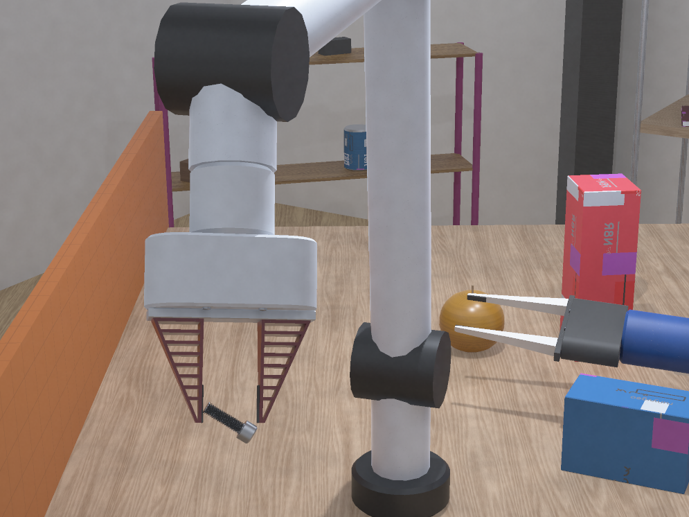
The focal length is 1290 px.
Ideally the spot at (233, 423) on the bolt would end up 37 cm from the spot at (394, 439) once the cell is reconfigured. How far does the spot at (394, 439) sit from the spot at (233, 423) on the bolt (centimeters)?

approximately 42 cm

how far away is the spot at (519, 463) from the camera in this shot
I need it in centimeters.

approximately 129.4 cm

